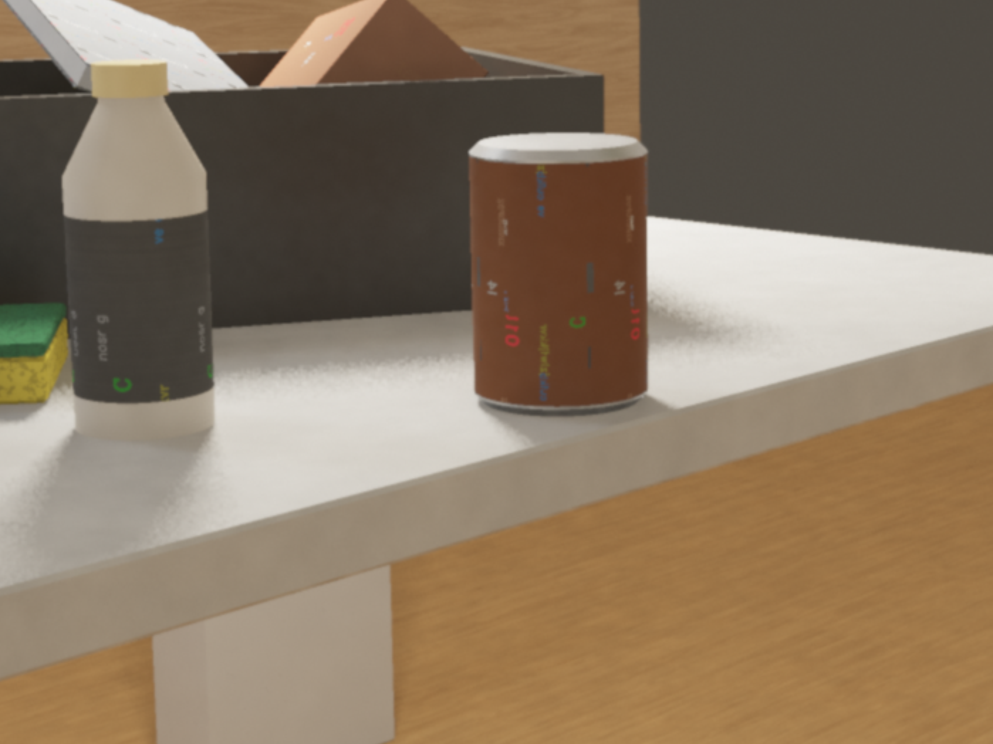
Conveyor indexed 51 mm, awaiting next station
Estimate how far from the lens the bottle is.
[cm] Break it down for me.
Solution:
True size: about 5.6 cm
Opposite edges: (65, 253), (207, 246)
Apparent size = sqrt((207 - 65)^2 + (253 - 246)^2) = 142 px
Focal length: about 2190 px
Distance = focal length * true size / apparent size = 2190 * 5.6 / 142 = 86.4 cm
